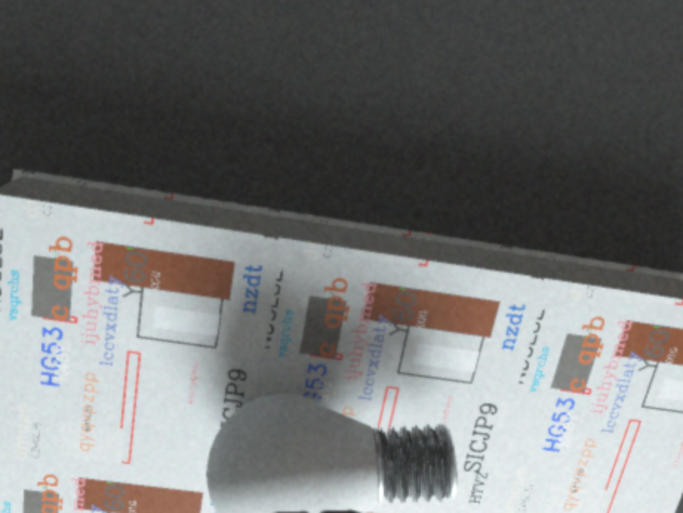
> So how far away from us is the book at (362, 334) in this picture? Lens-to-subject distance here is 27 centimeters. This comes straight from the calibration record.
27 centimeters
